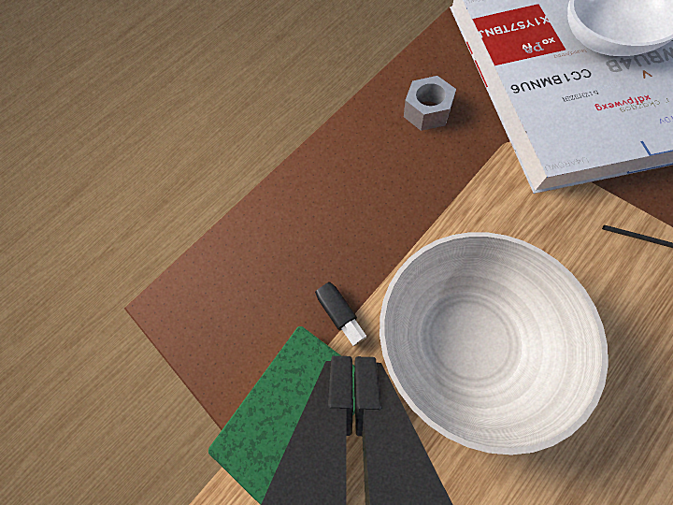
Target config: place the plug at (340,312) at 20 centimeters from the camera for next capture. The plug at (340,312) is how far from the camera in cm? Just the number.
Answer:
24
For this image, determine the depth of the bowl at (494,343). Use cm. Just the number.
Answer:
23
